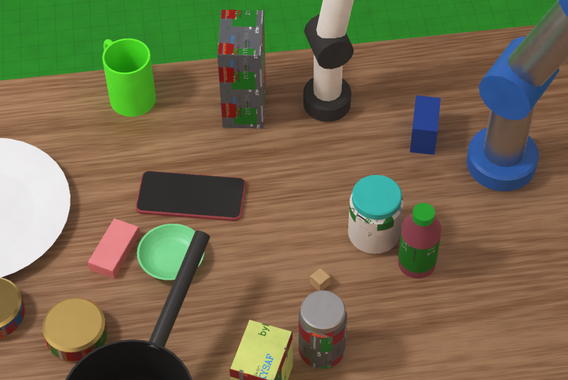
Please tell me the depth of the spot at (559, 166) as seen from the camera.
The camera depth at the spot at (559, 166) is 6.4 feet.
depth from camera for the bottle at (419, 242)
The depth of the bottle at (419, 242) is 5.8 feet.
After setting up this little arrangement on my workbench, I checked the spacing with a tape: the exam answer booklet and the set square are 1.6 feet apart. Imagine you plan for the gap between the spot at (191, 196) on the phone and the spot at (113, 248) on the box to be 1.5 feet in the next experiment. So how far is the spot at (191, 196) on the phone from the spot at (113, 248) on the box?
Straight-line distance, the spot at (191, 196) on the phone to the spot at (113, 248) on the box: 0.5 feet.
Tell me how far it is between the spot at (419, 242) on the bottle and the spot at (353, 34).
A string stretched from the spot at (419, 242) on the bottle to the spot at (353, 34) would measure 4.1 feet.
